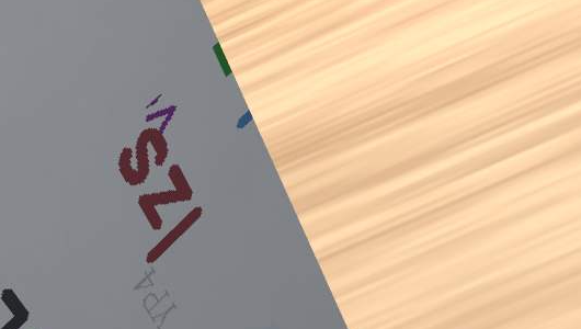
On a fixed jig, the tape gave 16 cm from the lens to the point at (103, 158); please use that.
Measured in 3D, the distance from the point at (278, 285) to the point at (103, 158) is 5 cm.
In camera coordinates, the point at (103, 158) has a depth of 16 cm.
